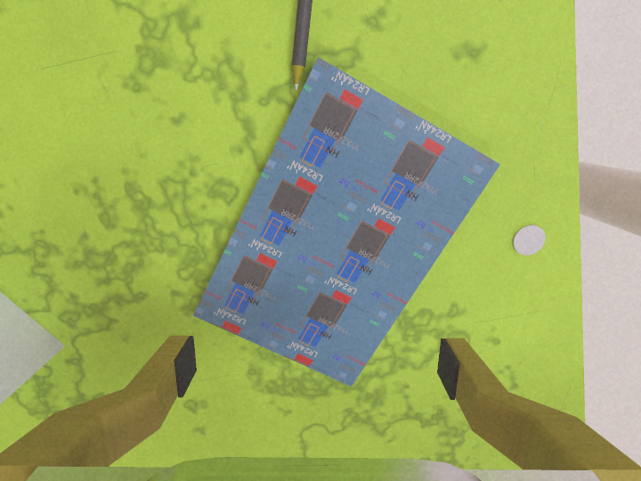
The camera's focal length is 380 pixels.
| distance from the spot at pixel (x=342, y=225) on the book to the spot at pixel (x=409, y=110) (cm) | 7.8 |
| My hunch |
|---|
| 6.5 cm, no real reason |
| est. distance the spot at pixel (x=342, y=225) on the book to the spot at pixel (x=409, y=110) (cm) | 7.8 |
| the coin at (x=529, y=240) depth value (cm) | 24.1 |
